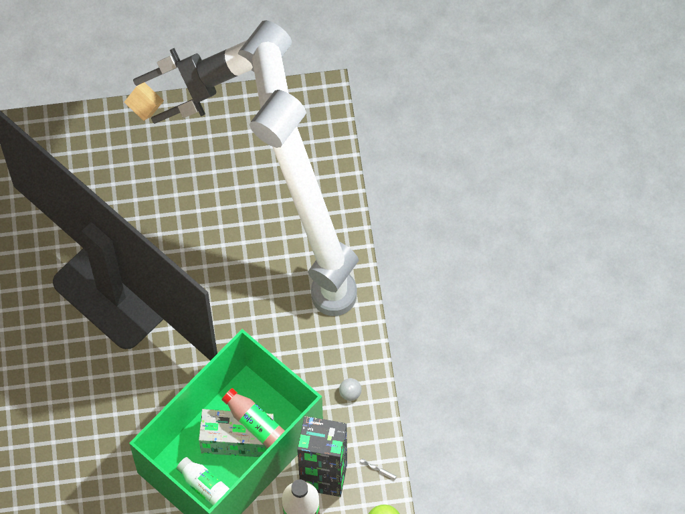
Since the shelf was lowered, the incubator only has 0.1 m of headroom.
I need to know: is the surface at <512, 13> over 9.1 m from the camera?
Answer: nope
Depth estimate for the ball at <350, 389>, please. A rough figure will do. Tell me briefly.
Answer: 4.3 m or so.
